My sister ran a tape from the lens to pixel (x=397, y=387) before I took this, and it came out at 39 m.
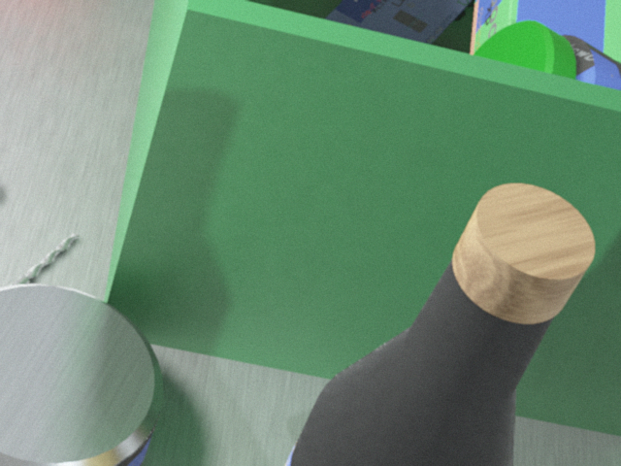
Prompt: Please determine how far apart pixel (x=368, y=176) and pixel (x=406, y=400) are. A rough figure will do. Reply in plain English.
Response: Around 15 cm.

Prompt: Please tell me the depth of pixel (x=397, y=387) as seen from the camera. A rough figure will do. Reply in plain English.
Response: 39 m can't be right. It looks like about 39 cm.

